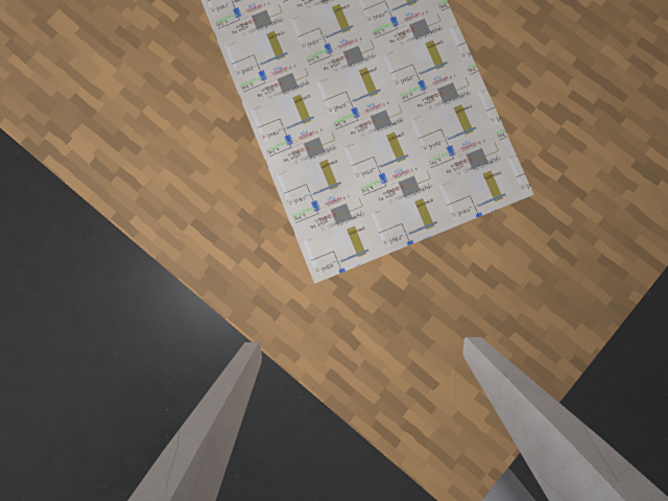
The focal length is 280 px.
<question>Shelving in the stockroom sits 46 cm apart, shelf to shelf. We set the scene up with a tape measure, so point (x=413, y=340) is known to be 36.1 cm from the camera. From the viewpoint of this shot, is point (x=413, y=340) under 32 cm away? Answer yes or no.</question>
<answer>no</answer>
